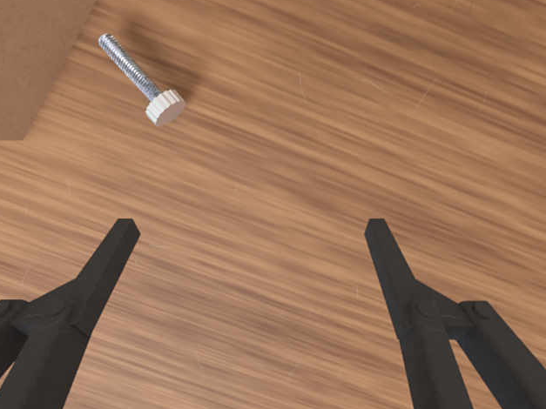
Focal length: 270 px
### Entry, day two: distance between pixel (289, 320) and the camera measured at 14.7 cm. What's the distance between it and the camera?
14.7 cm

